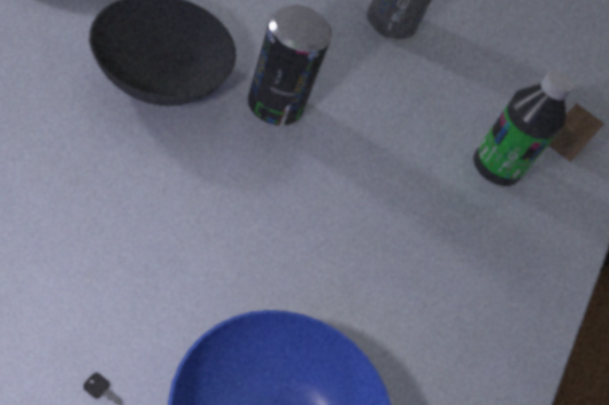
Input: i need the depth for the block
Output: 36 inches
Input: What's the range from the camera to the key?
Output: 25.3 inches
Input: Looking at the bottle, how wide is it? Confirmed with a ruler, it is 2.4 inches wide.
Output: 2.4 inches
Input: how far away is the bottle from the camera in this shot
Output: 32.5 inches
